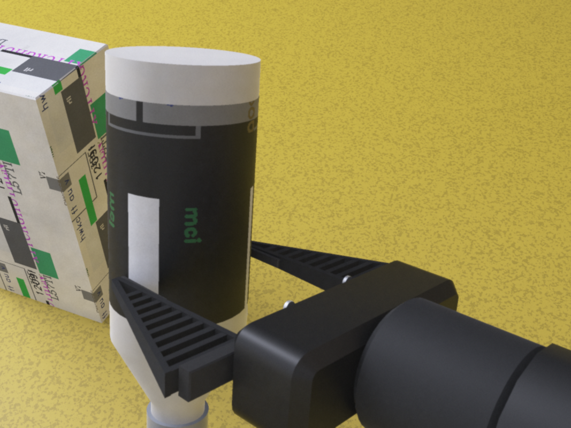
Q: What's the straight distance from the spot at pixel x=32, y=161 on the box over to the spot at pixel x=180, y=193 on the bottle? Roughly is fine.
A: Around 0.15 m.
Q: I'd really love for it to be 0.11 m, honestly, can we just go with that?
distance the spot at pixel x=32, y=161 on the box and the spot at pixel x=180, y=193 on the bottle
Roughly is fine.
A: Around 0.15 m.
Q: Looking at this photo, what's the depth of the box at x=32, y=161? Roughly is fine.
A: Around 0.38 m.
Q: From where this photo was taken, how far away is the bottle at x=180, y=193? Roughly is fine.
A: Around 0.27 m.
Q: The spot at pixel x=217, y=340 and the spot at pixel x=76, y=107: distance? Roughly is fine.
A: Around 0.19 m.
